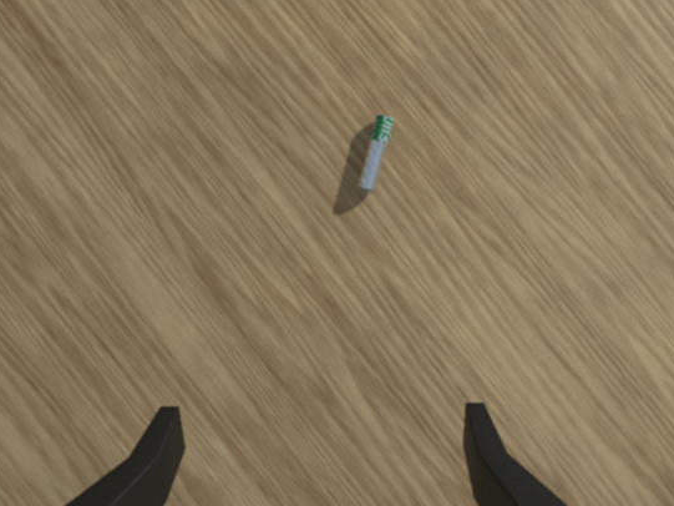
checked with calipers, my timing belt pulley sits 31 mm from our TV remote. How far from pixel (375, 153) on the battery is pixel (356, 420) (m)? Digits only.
0.158

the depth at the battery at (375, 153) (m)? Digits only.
0.366

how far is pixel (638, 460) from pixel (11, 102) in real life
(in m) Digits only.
0.433

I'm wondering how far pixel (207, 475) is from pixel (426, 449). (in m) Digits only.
0.133

